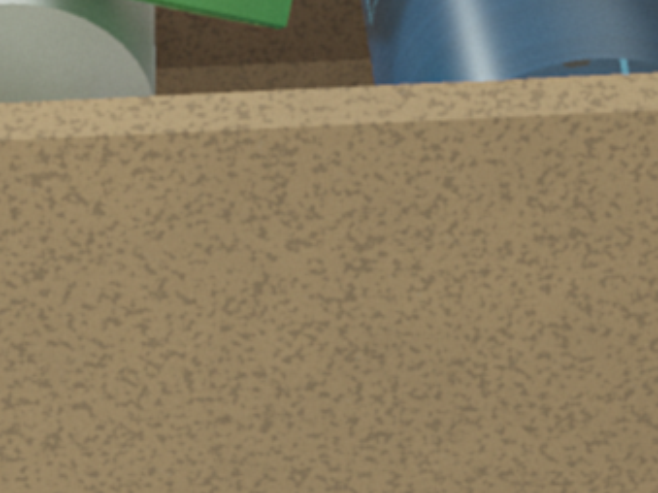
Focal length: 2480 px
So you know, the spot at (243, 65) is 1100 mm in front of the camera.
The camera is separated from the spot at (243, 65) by 1100 mm.
